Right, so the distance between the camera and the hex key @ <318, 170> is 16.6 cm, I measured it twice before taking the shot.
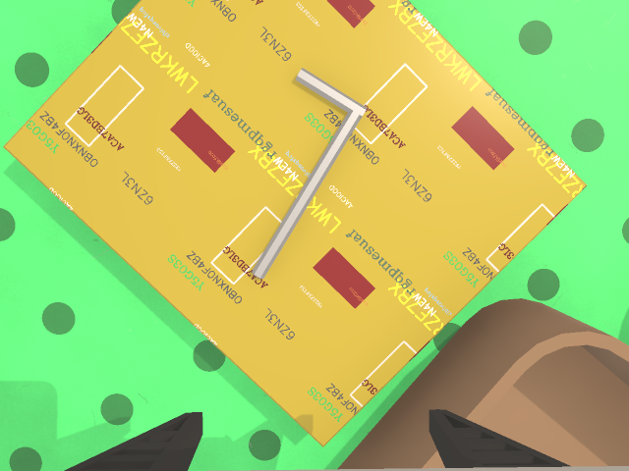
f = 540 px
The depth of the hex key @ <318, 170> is 16.6 cm.
